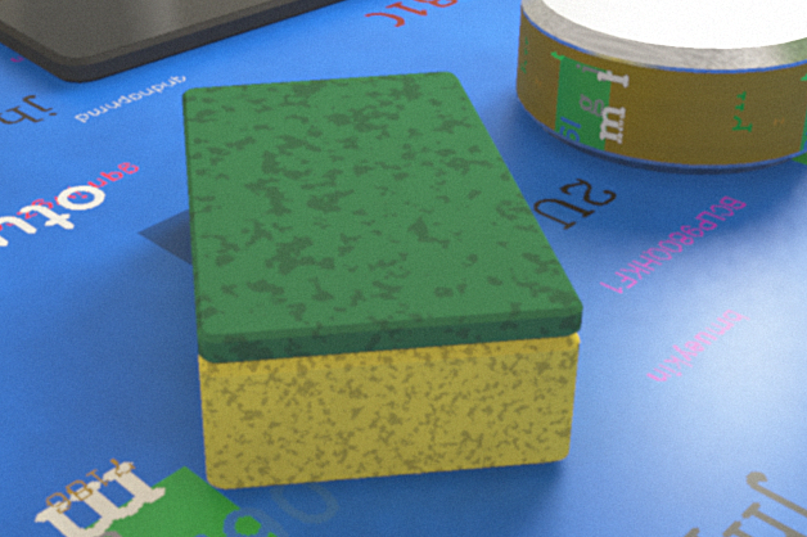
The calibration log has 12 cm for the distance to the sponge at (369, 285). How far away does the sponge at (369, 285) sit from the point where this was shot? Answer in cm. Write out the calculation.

Distance from the camera ≈ 12.0 cm, as given
Answer: 12.0 cm
